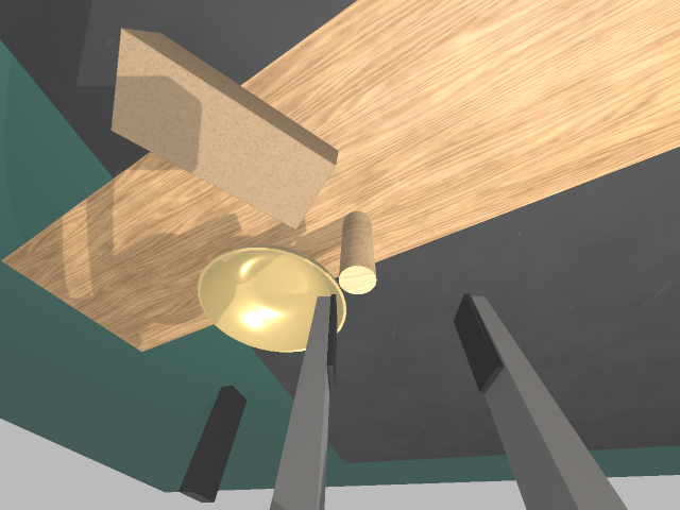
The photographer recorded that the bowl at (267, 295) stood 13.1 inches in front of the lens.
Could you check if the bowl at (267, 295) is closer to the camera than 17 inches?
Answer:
yes
